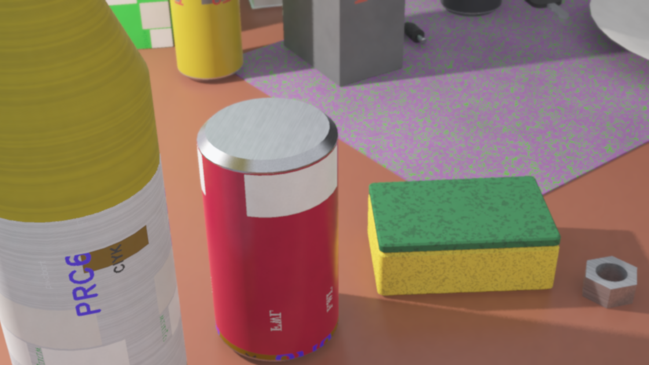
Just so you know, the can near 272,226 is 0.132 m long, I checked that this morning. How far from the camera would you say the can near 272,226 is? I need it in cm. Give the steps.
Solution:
Actual span: about 13.2 cm (your figure)
Edge pixels: (267, 98), (267, 361)
Span in the image = 361 - 98 = 263 px
Focal length: about 940 px
Distance from the camera = focal length * actual span / span in the image = 940 * 13.2 / 263 = 47.2 cm
